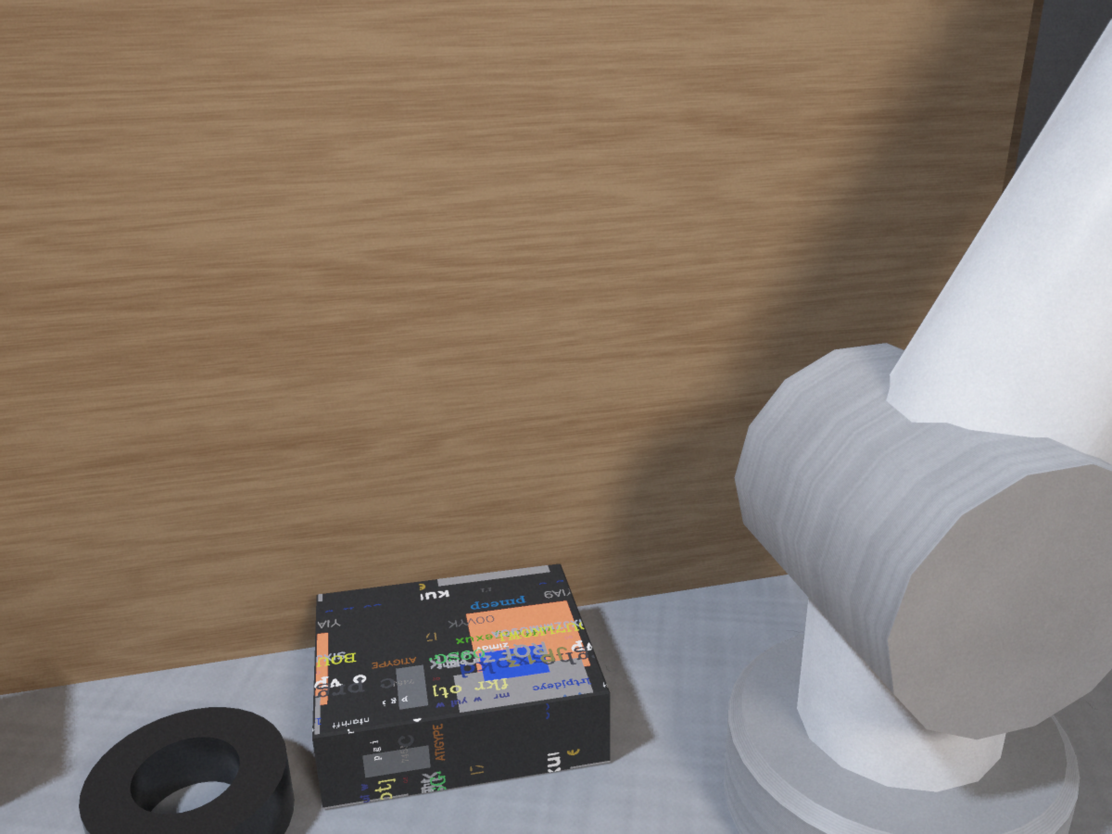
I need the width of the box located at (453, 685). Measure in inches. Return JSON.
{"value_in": 3.7}
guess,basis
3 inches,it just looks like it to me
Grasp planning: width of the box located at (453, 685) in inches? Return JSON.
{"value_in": 3.7}
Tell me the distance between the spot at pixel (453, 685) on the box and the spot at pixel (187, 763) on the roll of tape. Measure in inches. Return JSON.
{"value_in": 3.5}
